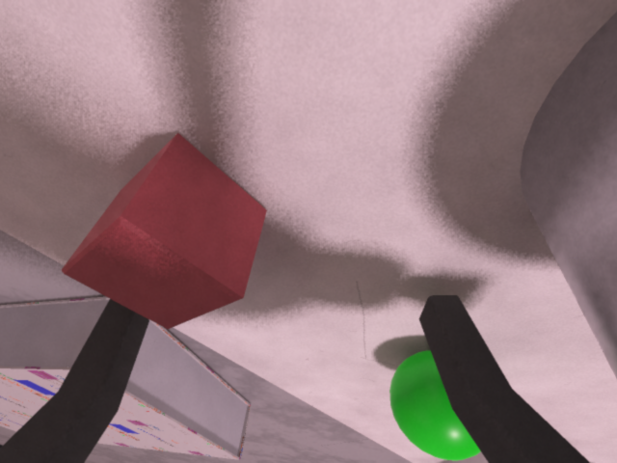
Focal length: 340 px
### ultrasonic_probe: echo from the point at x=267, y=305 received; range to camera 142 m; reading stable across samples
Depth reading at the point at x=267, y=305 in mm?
Roughly 142 mm. The 142 m figure must have the wrong number or unit.

